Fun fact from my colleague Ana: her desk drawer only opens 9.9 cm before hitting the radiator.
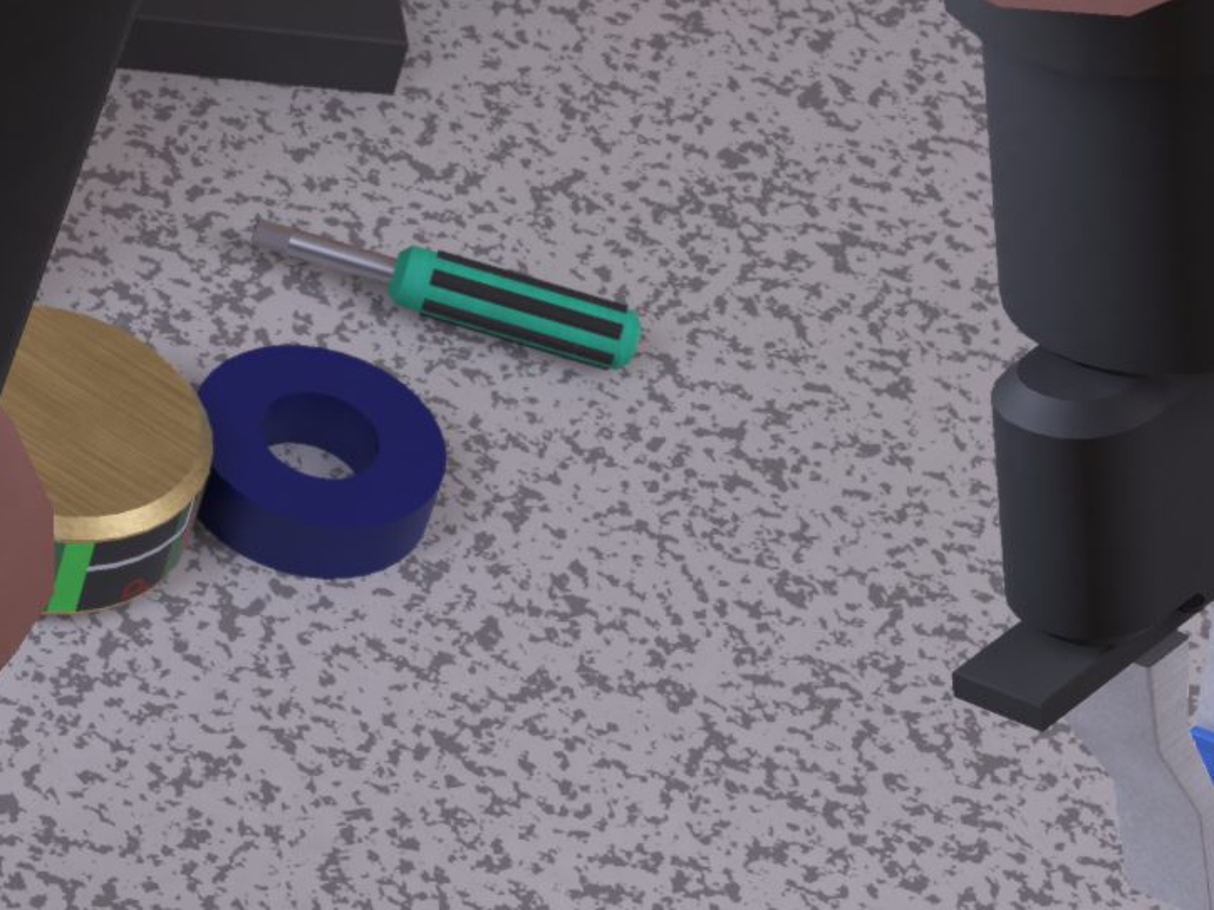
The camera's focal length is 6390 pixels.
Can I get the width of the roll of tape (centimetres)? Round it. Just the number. 6
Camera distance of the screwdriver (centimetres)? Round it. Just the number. 172
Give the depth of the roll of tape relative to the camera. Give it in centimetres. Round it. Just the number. 168
